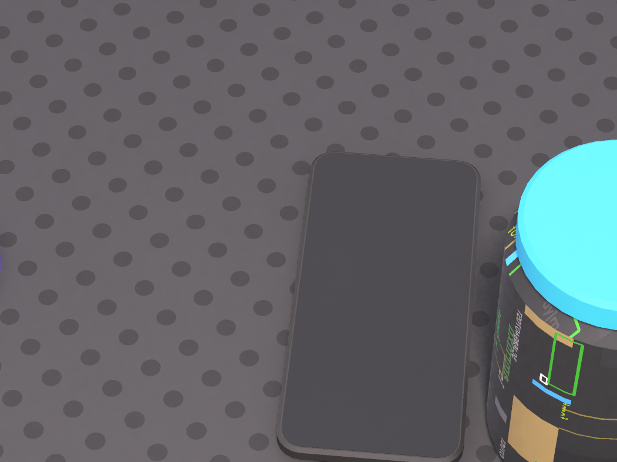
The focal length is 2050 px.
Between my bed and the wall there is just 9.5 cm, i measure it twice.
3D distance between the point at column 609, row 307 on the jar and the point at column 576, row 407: 6 cm
